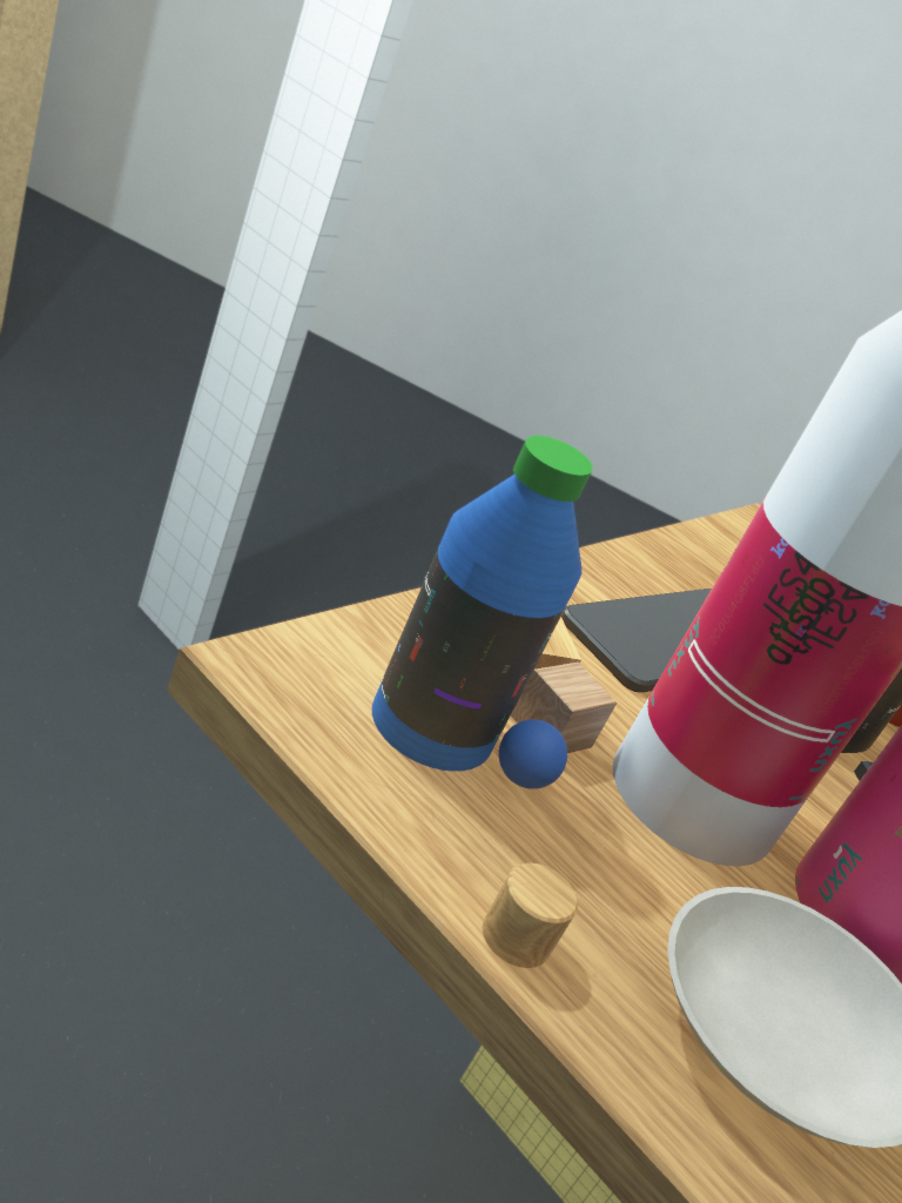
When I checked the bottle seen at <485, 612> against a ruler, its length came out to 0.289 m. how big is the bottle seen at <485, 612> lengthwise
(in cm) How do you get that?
True size ≈ 28.9 cm (given)
Answer: 28.9 cm
